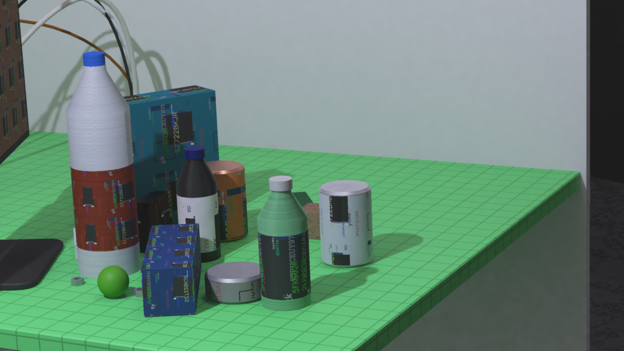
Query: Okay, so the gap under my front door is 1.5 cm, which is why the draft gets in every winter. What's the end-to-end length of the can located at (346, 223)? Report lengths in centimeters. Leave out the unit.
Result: 12
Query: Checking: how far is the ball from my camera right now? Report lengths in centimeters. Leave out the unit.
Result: 215
